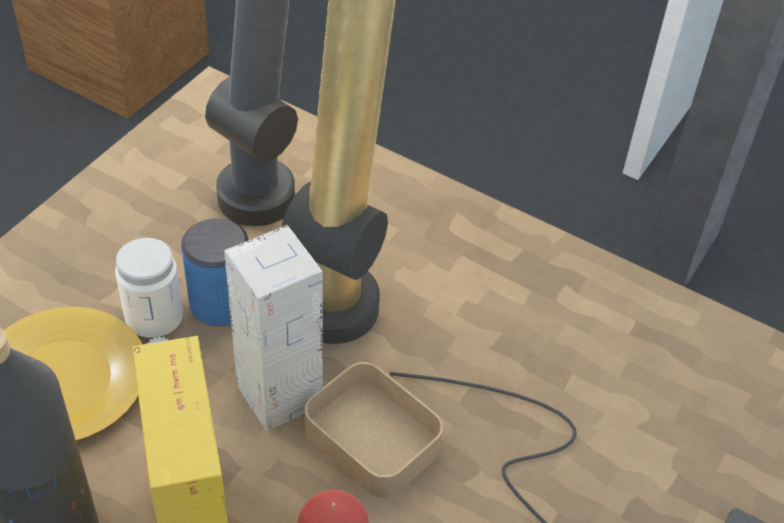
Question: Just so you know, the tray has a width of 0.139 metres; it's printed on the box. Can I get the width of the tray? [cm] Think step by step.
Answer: True size = 13.9 cm (given)
There's nothing to calculate: the width is 13.9 cm.
